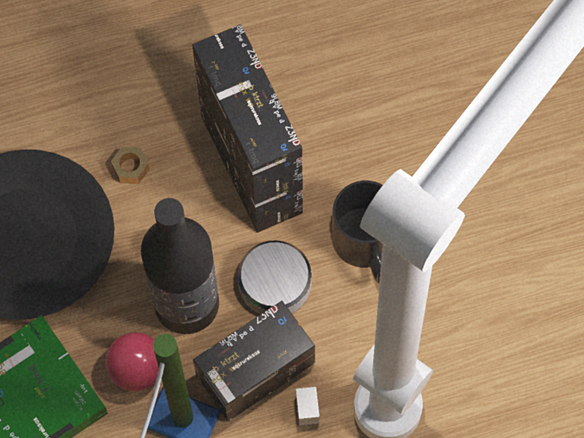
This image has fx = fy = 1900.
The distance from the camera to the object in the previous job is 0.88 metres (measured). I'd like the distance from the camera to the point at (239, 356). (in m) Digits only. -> 2.1
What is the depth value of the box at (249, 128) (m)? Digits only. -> 2.06
